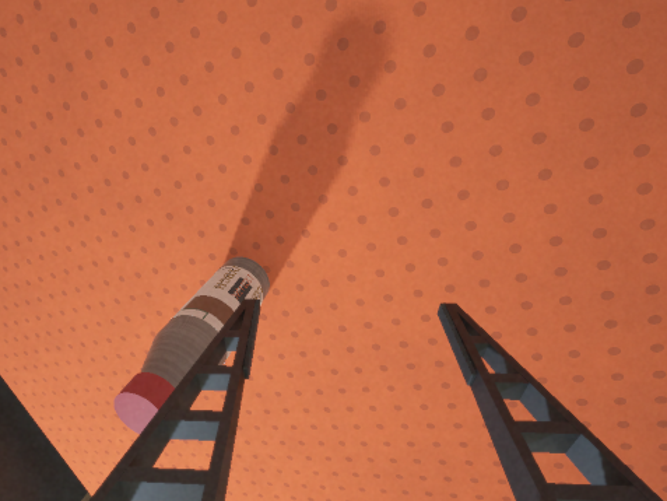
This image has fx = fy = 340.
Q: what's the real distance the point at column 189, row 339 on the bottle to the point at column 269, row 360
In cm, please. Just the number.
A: 13.6
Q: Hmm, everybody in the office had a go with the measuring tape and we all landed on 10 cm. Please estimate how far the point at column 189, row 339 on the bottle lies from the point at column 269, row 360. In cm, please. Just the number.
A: 10
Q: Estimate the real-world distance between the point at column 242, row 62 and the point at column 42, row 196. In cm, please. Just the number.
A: 16.9
